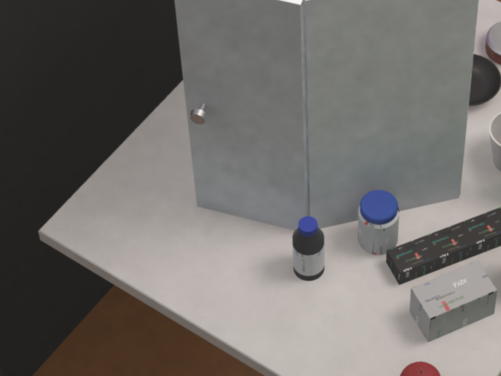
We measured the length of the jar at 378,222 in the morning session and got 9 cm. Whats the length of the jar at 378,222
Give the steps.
Physical size = 9.0 cm (from the question)
Answer: 9.0 cm
